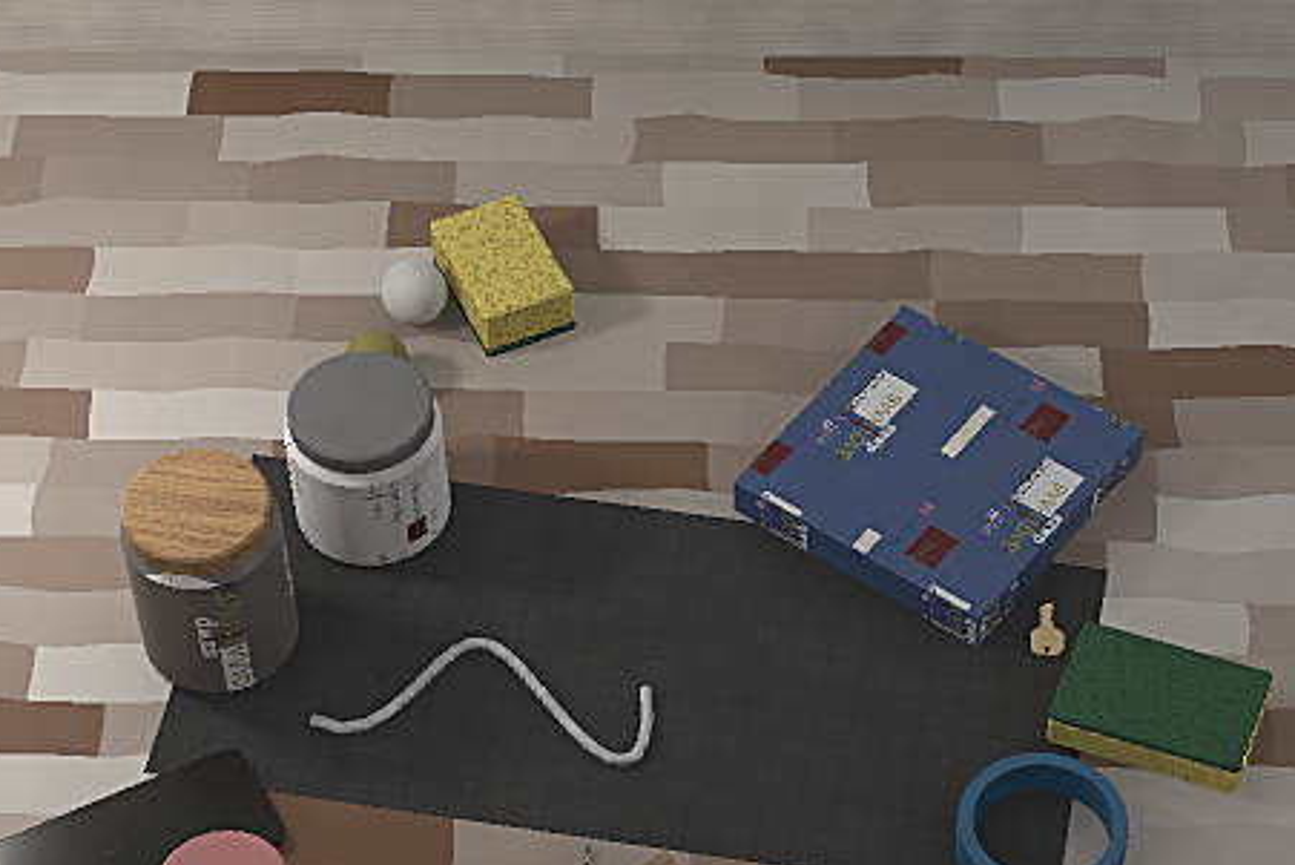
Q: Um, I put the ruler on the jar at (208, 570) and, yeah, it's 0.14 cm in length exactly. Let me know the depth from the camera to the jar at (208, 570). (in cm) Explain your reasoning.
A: 0.14 cm can't be right, so I'll go by the picture.
True span ≈ 13.6 cm
Edge pixels: (183, 453), (236, 689)
Span in the image = √((236 - 183)² + (689 - 453)²) = 242 px
Focal length ≈ 3550 px
Distance = focal length · true span / span in the image = 3550 · 13.6 / 242 = 199.5 cm
